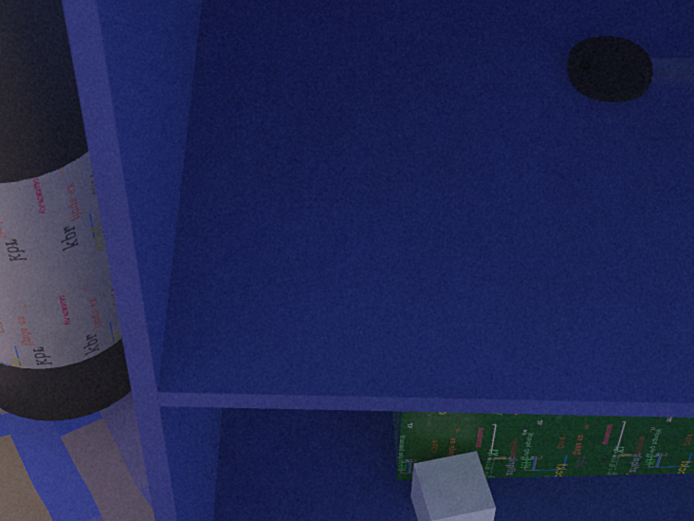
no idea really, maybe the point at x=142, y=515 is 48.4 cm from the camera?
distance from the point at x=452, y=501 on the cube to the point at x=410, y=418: 3.7 cm
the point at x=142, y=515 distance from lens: 61.8 cm
